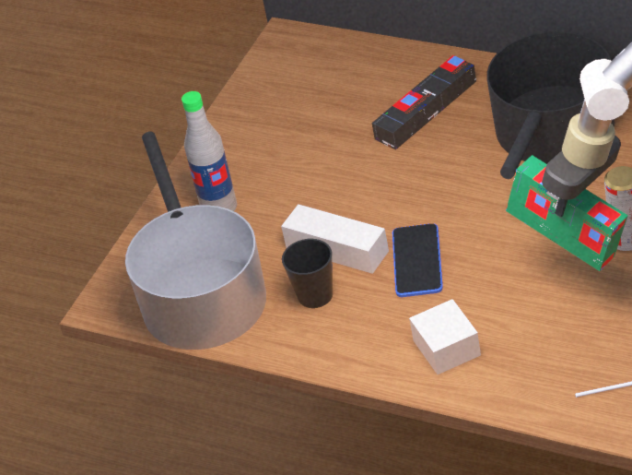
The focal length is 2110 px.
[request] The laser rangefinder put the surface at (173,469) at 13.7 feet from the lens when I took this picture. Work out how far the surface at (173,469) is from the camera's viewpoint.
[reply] 13.7 feet
